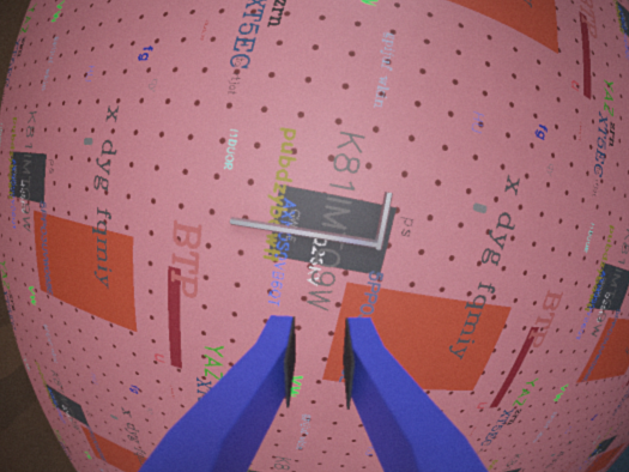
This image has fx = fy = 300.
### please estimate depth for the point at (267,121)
It's about 15.2 cm away.

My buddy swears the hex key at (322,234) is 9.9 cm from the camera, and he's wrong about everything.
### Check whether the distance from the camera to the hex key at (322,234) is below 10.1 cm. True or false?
false

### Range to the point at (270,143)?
Estimated at 15.4 cm.

